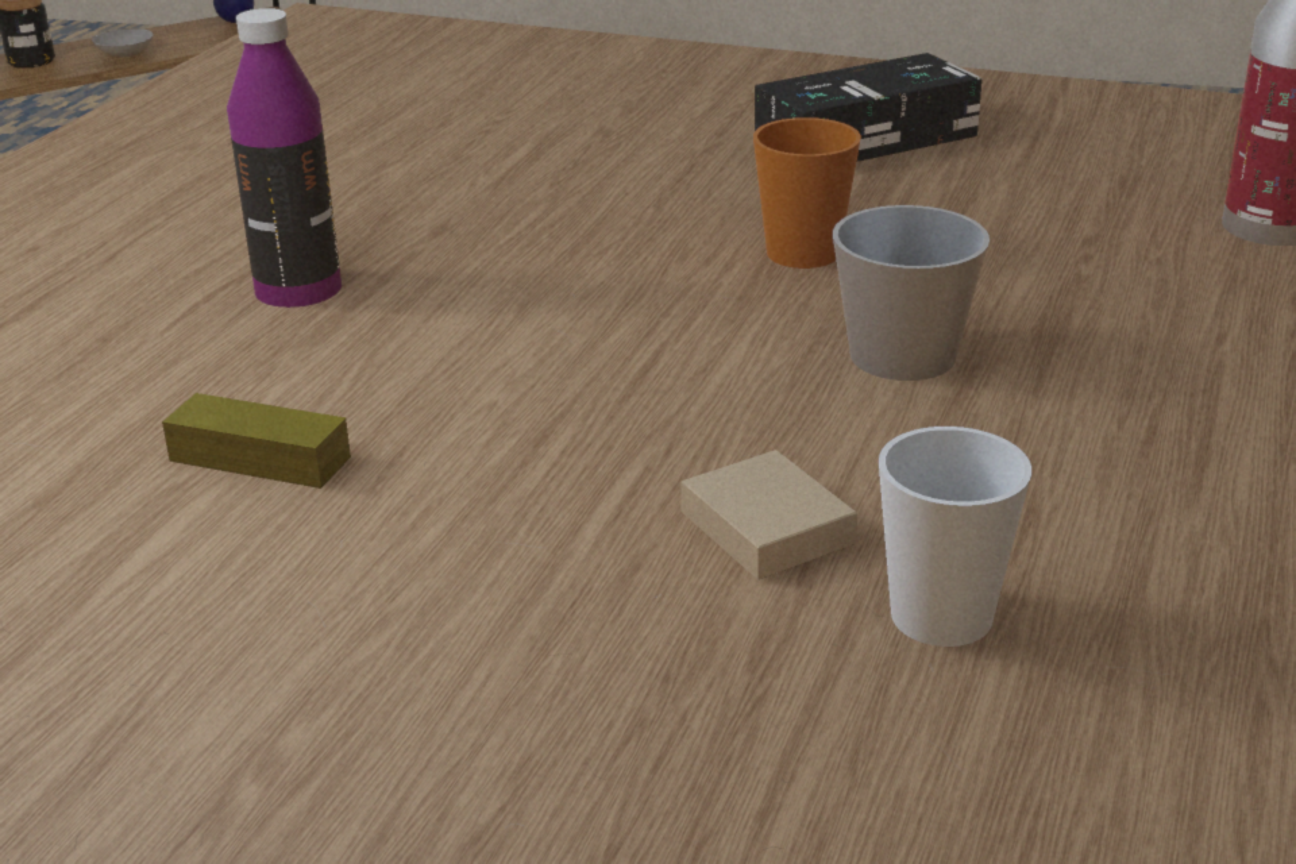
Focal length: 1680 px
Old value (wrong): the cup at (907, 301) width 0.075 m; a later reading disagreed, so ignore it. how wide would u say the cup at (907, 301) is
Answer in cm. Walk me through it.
Distance from the camera ≈ 98.4 cm
Opposite edges: (841, 292), (974, 292)
Apparent size = 974 - 841 = 133 px
True size = distance from the camera × apparent size / focal length = 98.4 × 133 / 1680 = 7.8 cm
